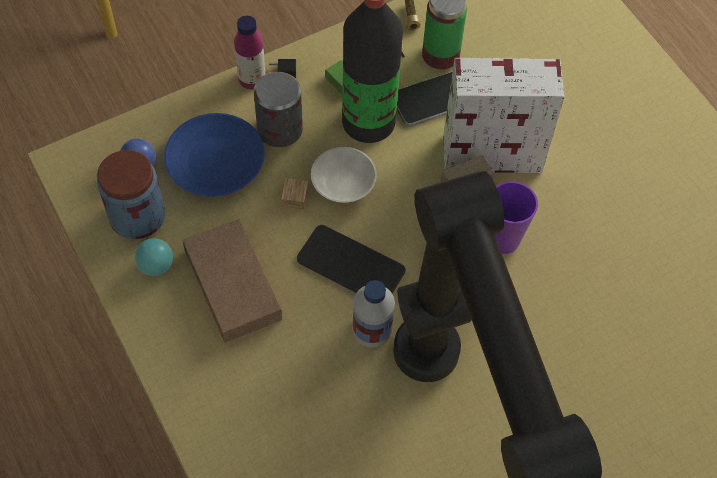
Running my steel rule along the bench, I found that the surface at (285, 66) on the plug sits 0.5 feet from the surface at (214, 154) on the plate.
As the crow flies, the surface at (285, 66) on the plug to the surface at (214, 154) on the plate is 0.5 feet.
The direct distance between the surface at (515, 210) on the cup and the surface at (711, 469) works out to 1.2 feet.
